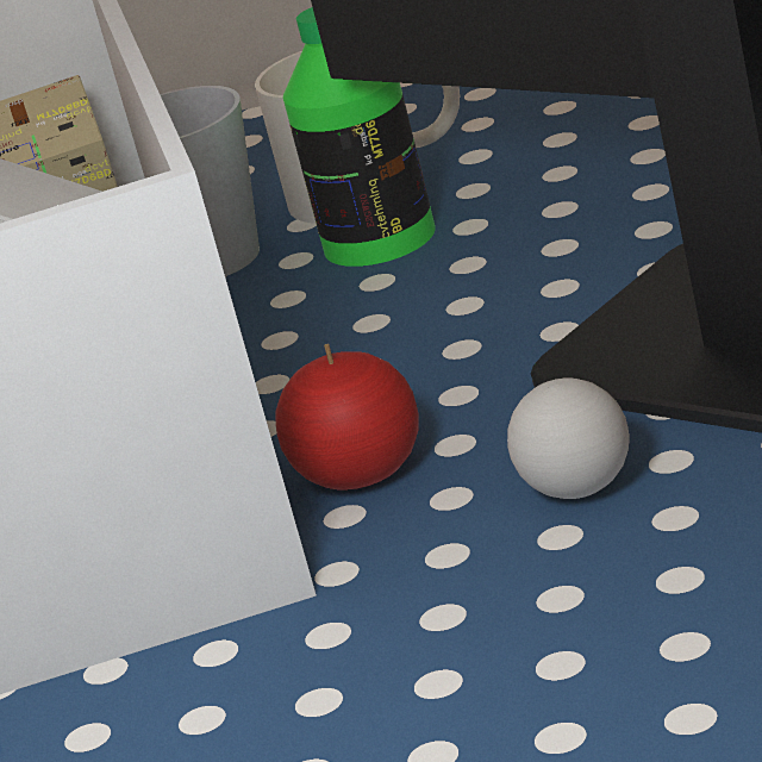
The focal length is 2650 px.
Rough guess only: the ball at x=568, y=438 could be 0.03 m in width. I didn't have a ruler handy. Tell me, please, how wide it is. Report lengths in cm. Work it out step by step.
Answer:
Depth: about 123.1 cm
Opposite edges: (525, 480), (610, 396)
Apparent size = sqrt((610 - 525)^2 + (480 - 396)^2) = 120 px
Physical size = depth * apparent size / focal length = 123.1 * 120 / 2650 = 5.6 cm
